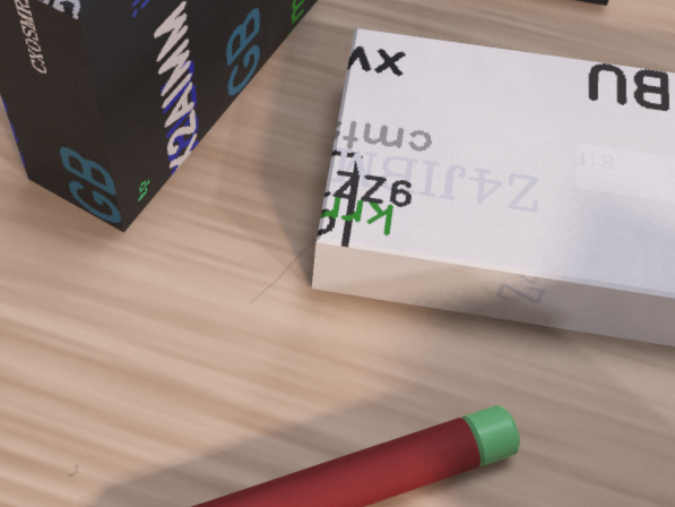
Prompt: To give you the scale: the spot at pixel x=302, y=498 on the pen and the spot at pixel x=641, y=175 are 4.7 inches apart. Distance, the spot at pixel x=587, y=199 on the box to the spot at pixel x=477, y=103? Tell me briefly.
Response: Straight line: 1.5 inches.

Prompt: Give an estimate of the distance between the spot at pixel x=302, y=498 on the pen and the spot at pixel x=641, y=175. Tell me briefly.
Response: 4.7 inches

